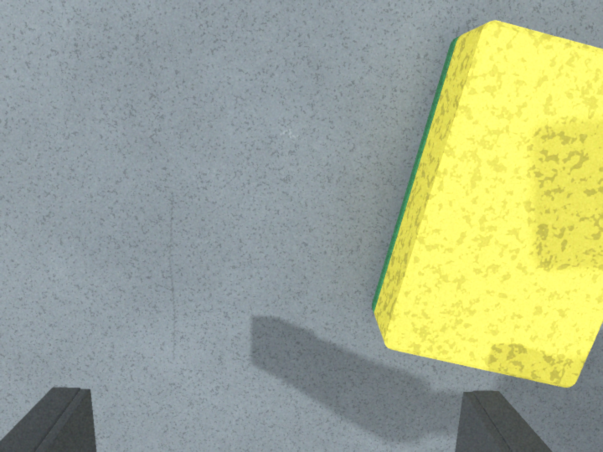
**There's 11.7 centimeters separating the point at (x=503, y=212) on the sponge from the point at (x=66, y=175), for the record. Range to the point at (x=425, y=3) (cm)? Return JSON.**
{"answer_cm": 11.8}

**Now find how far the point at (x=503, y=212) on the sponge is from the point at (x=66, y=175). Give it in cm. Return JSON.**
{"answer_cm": 11.7}

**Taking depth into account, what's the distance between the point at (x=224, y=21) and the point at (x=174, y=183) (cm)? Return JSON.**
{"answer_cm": 4.6}

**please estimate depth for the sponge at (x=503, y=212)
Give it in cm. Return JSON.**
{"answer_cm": 10.7}

